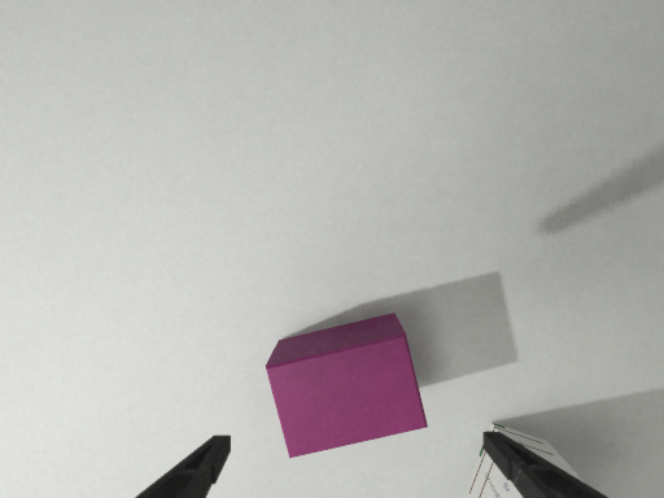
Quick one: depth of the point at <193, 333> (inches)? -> 10.8 inches
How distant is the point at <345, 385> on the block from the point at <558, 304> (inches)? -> 5.6 inches
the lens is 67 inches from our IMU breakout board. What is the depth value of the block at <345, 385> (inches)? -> 8.8 inches
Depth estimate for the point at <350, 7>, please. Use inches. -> 10.1 inches
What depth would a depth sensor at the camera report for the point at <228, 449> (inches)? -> 5.9 inches
